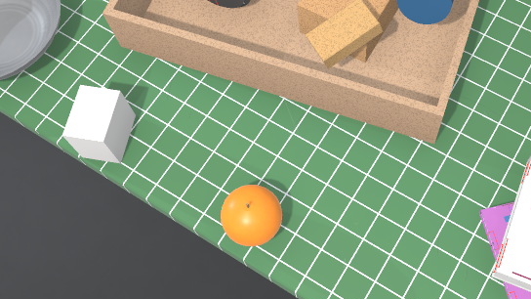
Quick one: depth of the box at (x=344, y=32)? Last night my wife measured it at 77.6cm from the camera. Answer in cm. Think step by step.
Distance from the camera = 77.6 cm (given)
There's nothing to calculate: the depth is 77.6 cm.
